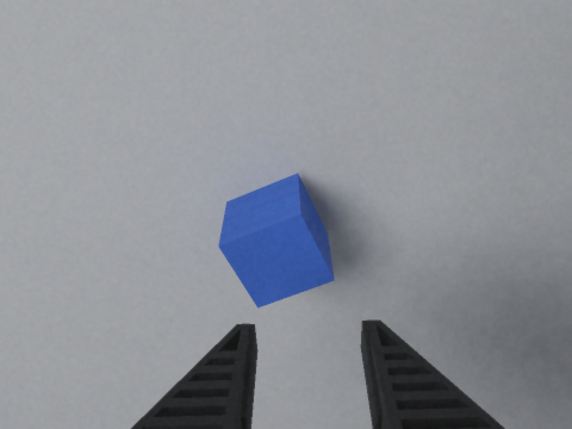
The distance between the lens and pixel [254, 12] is 184 mm.
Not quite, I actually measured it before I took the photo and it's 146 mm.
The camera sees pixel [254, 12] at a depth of 146 mm.
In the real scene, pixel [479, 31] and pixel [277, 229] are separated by 86 mm, point to point.
